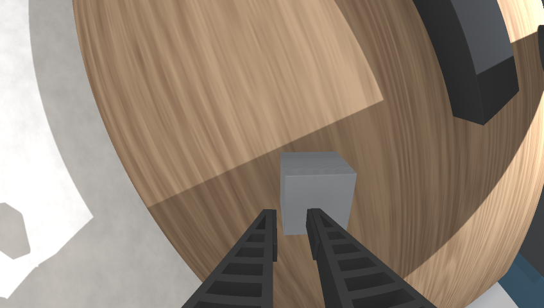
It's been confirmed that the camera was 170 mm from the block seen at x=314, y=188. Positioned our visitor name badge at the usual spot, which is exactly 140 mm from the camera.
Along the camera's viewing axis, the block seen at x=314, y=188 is 170 mm out.
